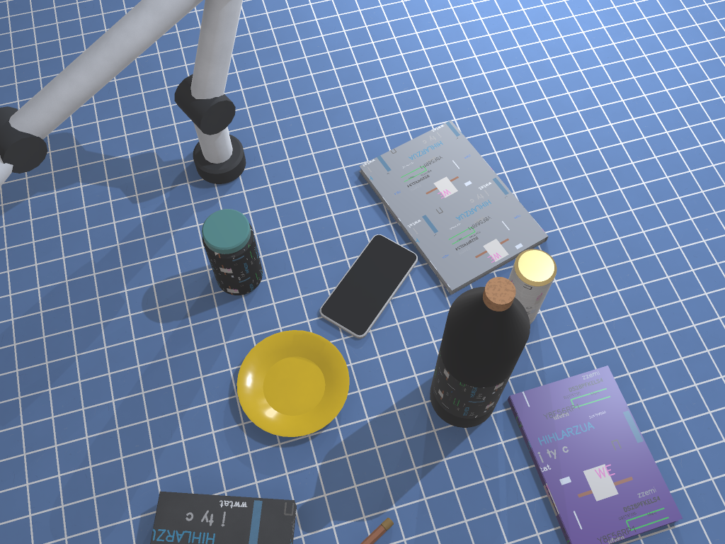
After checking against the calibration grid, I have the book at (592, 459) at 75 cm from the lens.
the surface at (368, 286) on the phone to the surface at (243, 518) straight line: 27.6 cm
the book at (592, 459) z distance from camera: 75 cm
